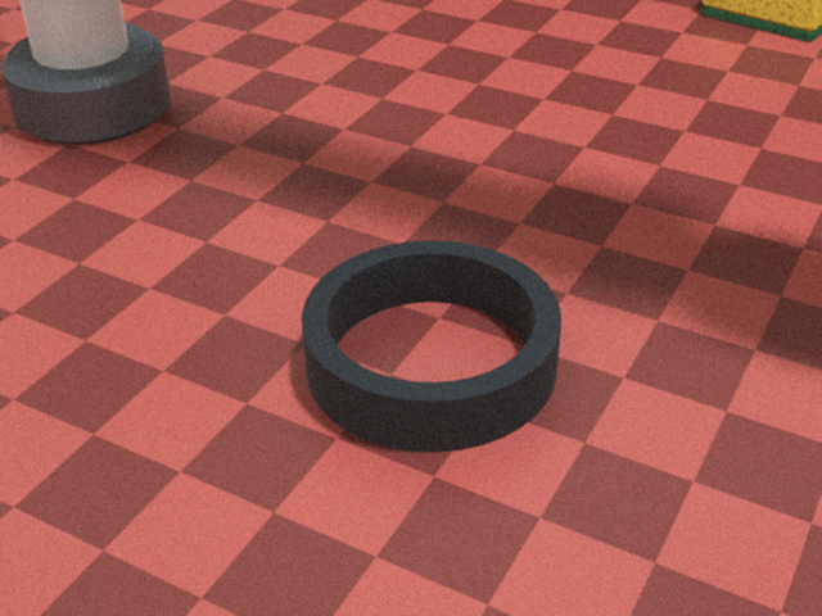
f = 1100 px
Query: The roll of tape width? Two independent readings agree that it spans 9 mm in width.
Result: 9 mm can't be right. It looks like about 9 centimetres.
